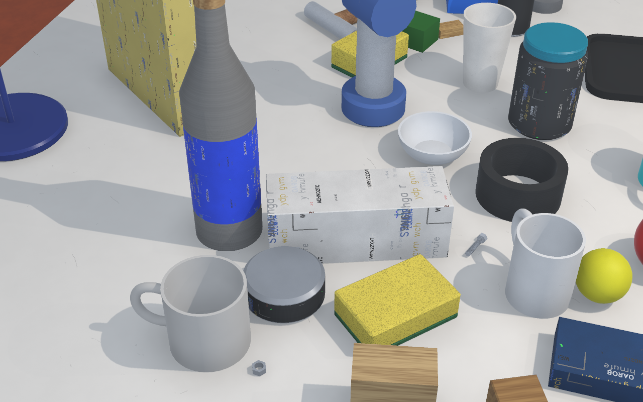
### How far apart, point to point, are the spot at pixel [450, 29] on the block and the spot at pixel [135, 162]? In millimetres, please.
About 527 millimetres.

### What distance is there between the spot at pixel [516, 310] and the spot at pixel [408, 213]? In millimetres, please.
Estimated: 149 millimetres.

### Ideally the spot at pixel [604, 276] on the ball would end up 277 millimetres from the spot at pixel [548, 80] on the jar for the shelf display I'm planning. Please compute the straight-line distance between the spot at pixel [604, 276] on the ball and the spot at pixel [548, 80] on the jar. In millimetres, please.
They're about 293 millimetres apart.

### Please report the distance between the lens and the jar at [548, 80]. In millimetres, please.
The jar at [548, 80] sits about 1078 millimetres away.

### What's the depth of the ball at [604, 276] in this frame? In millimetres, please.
Depth: 886 millimetres.

